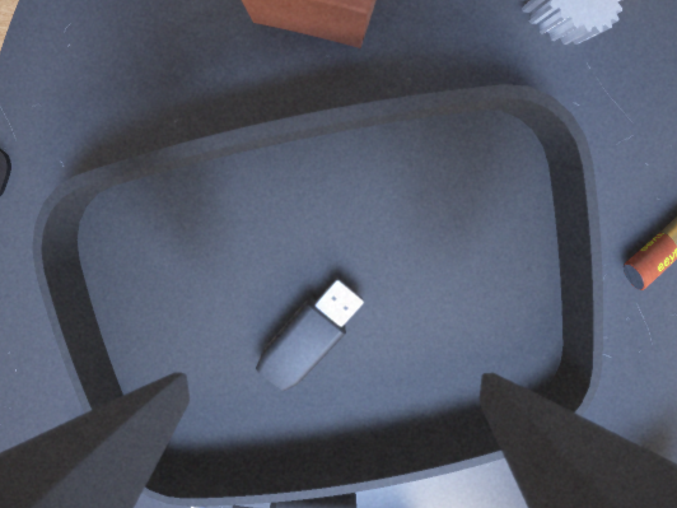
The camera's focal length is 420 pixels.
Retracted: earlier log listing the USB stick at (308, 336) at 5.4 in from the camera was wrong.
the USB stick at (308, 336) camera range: 5.6 in
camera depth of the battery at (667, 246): 5.4 in
